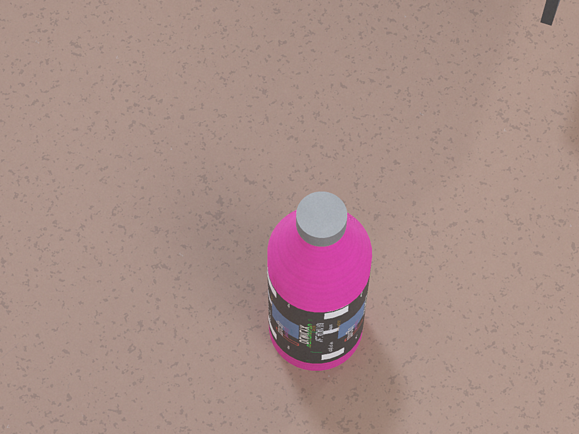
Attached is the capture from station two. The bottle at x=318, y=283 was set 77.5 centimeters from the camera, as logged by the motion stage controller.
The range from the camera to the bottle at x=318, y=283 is 77.5 centimeters.
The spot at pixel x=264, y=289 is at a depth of 89.6 centimeters.
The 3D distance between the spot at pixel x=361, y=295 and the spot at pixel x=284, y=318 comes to 4.5 centimeters.
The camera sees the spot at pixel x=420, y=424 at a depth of 86.4 centimeters.
